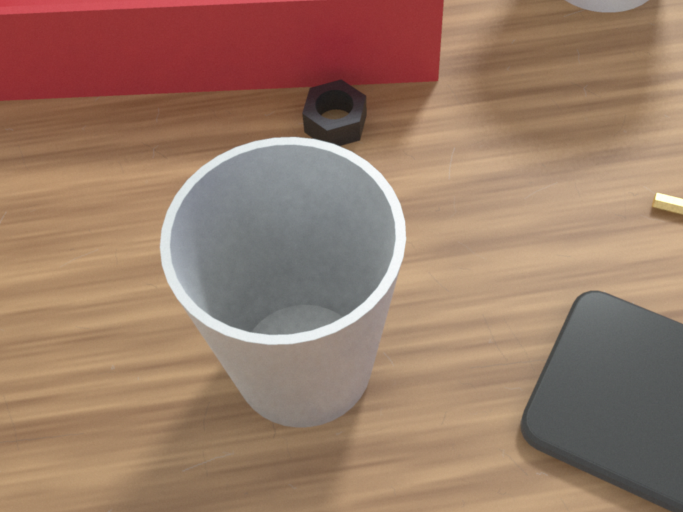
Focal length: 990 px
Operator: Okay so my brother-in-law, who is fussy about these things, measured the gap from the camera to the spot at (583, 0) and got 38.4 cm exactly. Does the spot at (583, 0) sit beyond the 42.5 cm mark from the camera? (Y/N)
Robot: N.
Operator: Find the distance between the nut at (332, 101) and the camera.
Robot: 36.1 cm.
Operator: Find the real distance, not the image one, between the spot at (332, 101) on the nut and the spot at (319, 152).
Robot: 10.2 cm.
